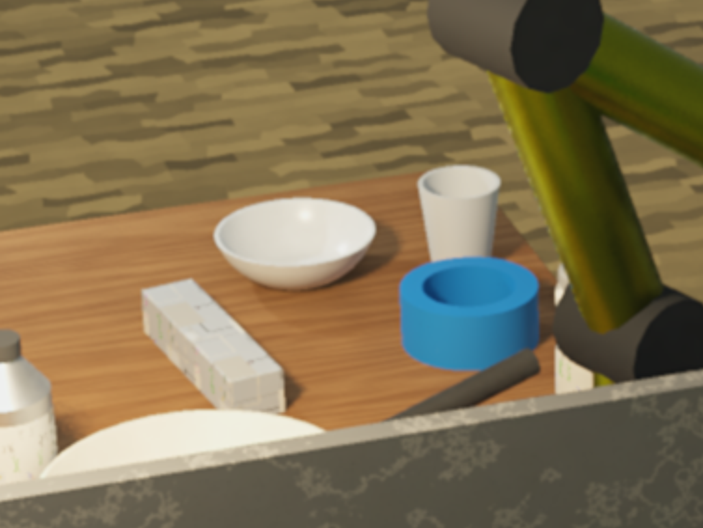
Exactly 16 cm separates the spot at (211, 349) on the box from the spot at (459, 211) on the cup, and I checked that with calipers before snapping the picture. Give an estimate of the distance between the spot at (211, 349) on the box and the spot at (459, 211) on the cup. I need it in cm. 16 cm
